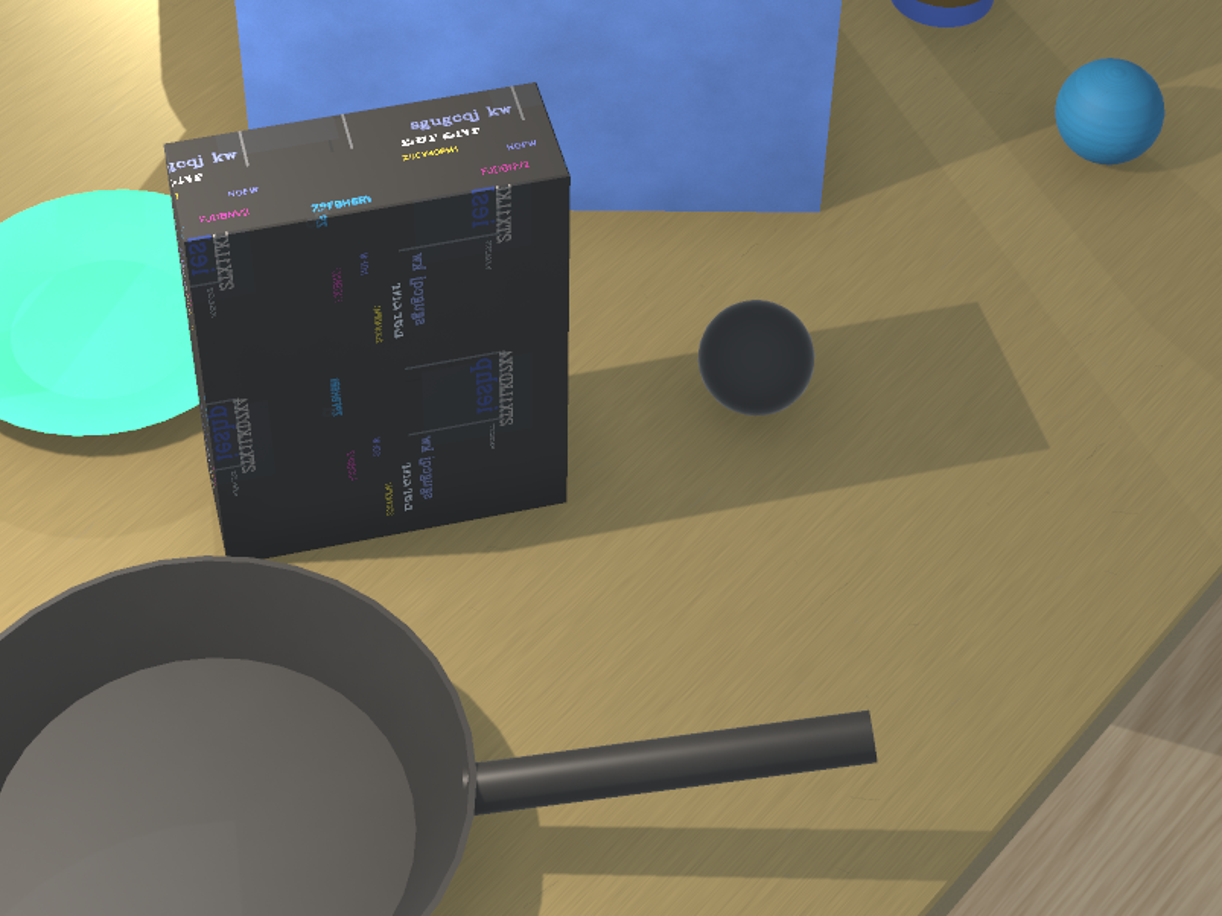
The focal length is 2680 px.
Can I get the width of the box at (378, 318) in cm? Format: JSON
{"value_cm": 16.6}
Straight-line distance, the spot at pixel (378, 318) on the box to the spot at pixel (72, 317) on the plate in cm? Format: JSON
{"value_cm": 26.5}
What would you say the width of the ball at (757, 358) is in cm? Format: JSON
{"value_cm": 5.5}
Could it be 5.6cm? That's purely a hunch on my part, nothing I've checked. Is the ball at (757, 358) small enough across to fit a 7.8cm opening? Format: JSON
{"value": true}
